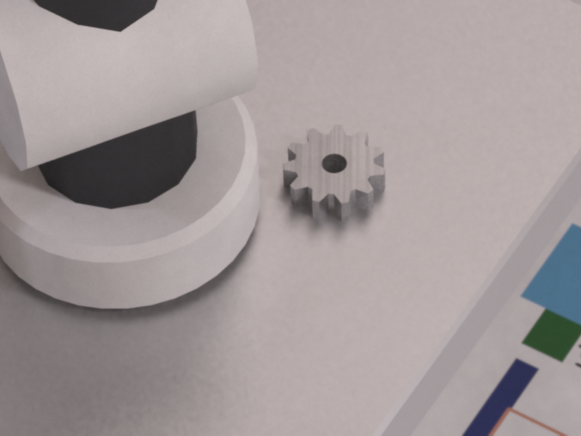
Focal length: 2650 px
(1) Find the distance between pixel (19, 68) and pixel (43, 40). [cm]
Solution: about 1.2 cm
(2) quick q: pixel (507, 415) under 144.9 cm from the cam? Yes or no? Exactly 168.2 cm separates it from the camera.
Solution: no
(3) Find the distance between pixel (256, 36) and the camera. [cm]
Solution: about 102.6 cm
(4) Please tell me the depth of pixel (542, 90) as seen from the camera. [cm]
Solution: about 100.5 cm
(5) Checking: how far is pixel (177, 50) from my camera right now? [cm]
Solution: about 87.1 cm
